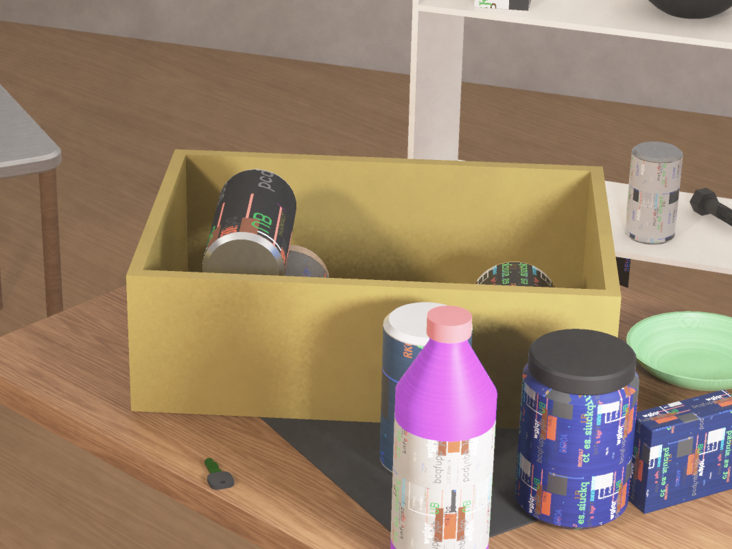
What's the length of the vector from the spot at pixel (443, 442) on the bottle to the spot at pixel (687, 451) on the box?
0.7 feet
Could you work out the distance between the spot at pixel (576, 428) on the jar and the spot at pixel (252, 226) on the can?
1.1 feet
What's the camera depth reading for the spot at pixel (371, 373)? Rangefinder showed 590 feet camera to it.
Roughly 5 feet. The 590 feet figure must have the wrong number or unit.
